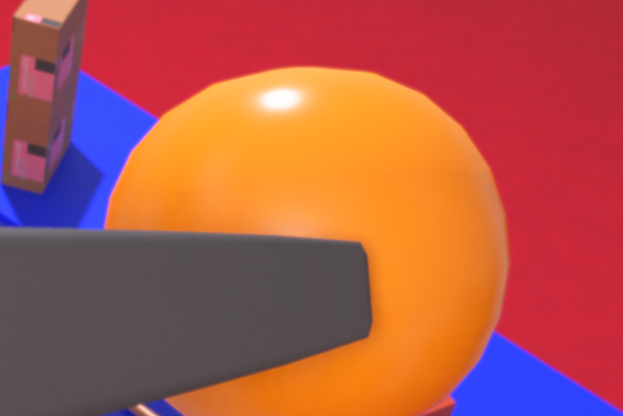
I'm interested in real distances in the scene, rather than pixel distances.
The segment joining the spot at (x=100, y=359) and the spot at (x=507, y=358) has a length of 1.004 m.
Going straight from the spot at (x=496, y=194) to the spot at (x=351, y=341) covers 0.053 m.
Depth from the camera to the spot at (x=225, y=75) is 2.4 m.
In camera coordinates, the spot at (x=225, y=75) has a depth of 2.4 m.
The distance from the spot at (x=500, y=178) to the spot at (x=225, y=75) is 0.553 m.
